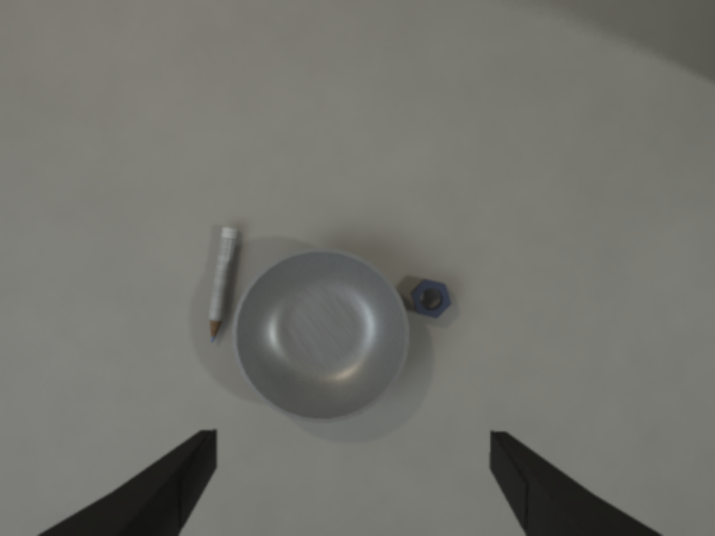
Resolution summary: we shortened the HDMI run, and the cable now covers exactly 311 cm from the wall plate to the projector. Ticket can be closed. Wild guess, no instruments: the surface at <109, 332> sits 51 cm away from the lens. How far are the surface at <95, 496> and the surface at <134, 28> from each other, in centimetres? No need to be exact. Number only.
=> 35
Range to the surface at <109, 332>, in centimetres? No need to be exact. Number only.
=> 44
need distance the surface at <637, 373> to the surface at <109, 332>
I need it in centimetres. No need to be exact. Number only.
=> 40
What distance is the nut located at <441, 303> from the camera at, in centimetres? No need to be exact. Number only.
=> 42
